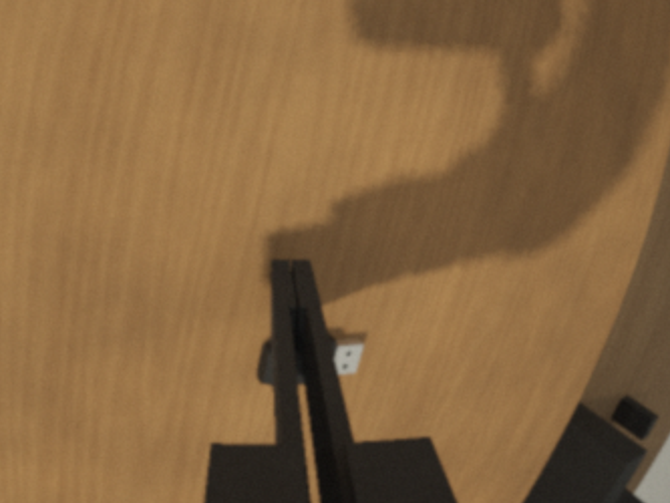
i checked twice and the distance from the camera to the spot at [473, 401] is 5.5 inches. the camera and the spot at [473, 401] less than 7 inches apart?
yes
